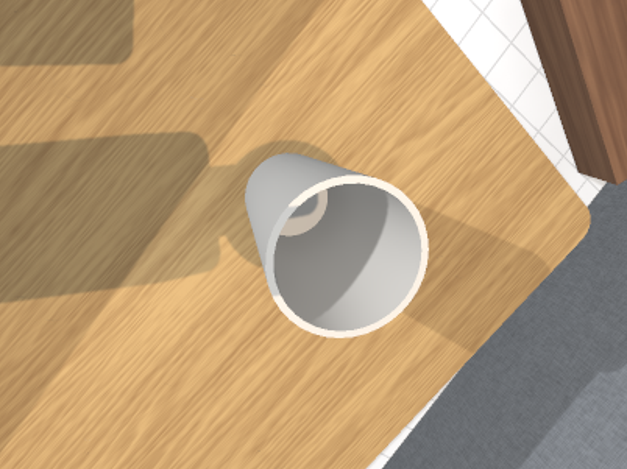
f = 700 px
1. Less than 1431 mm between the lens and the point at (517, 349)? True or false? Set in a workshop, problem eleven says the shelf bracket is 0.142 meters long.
true
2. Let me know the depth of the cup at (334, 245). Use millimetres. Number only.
345
